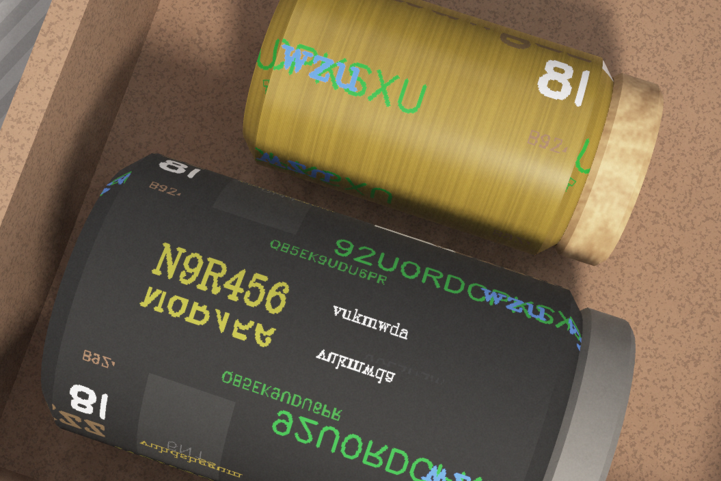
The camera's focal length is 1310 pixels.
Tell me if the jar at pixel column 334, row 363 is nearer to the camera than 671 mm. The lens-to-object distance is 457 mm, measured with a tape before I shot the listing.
Yes

